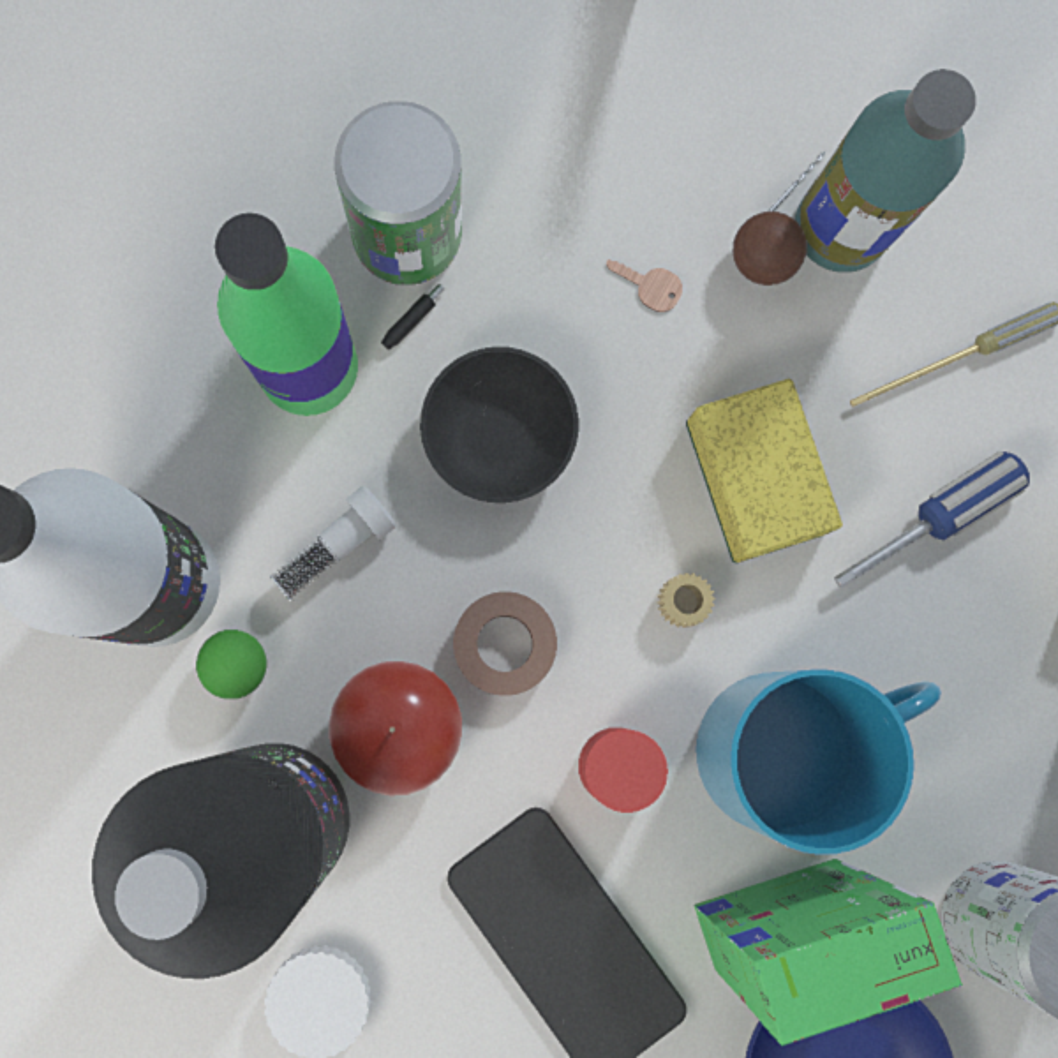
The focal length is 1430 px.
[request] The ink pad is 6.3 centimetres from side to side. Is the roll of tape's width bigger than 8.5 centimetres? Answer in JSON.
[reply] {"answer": false}
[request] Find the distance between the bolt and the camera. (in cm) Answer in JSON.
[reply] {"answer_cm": 81.6}
